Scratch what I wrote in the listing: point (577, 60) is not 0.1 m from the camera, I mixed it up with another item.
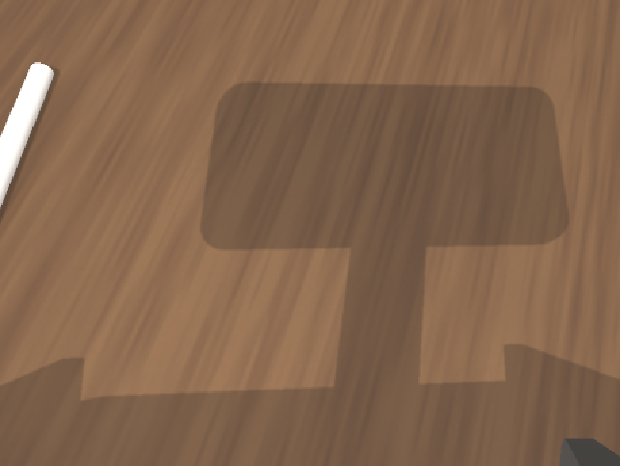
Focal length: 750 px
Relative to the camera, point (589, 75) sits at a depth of 0.181 m.
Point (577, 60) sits 0.183 m from the camera.
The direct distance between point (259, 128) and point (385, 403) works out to 0.065 m.
